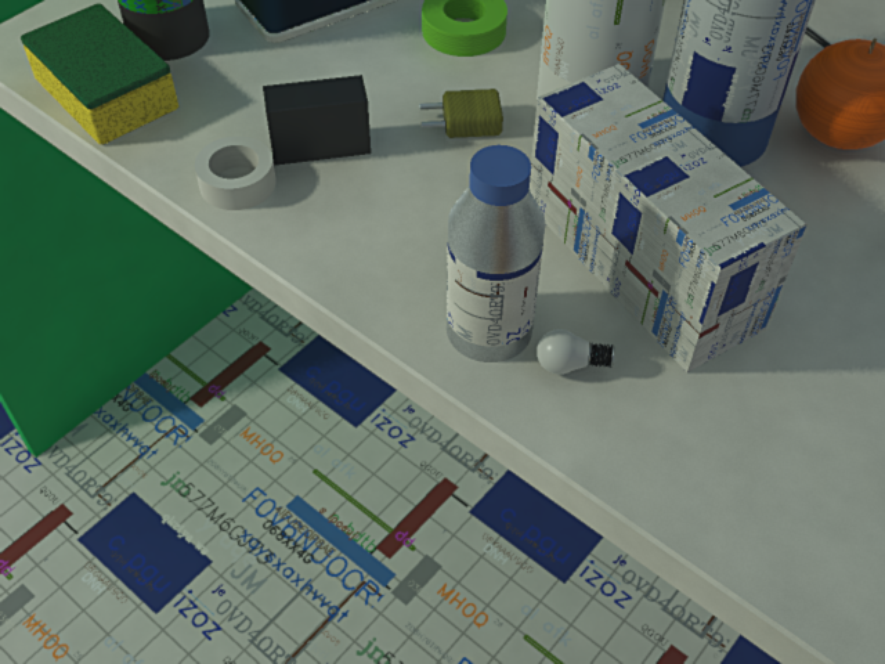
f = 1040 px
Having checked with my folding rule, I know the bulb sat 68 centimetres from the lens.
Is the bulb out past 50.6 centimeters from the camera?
Yes.
